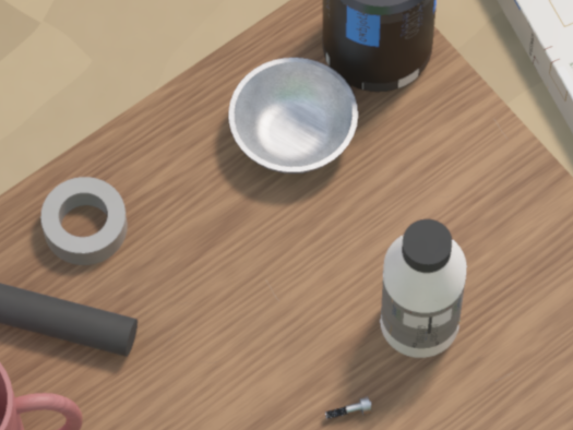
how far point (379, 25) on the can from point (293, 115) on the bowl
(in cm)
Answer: ~11 cm
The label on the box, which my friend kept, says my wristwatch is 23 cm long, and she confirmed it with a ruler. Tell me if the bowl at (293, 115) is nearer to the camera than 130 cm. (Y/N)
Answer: N
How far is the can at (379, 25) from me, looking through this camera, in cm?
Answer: Close to 163 cm.
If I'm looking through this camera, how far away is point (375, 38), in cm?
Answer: Looks like 165 cm.
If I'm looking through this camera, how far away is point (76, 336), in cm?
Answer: Depth: 162 cm.
